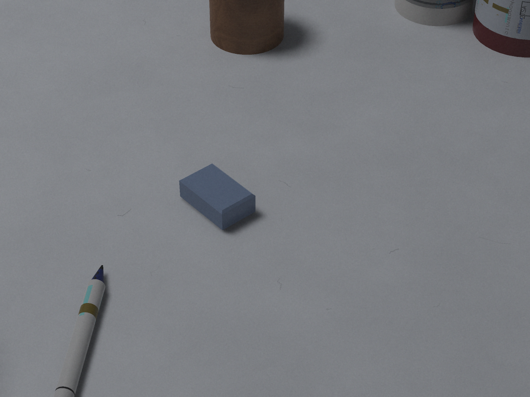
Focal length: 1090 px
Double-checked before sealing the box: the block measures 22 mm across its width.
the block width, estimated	22 mm.
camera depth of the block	502 mm.
